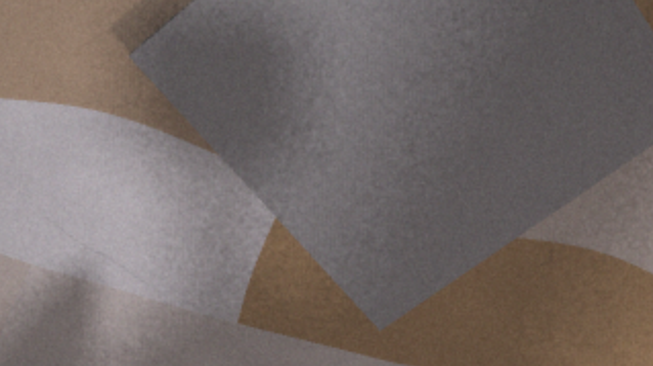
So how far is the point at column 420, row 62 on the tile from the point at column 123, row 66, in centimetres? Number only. 6.8
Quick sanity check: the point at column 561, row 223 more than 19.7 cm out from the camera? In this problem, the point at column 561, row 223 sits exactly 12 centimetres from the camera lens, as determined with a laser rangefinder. No
